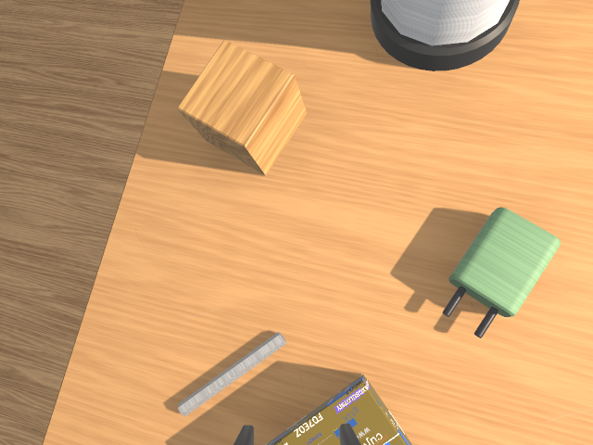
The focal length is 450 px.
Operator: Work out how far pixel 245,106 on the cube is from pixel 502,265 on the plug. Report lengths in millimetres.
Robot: about 162 millimetres
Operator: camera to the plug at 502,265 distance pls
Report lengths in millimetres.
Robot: about 235 millimetres
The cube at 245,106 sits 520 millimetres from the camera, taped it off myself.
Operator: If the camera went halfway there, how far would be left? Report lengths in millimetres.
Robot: 260 millimetres
